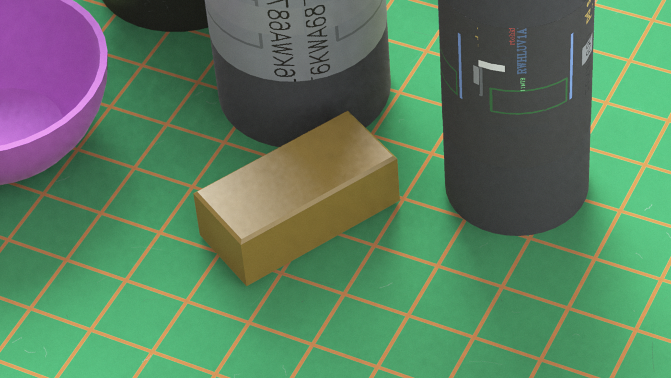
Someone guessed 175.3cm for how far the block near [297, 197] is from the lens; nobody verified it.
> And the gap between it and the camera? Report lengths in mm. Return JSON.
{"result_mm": 885}
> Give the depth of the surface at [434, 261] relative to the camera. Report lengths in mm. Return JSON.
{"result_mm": 894}
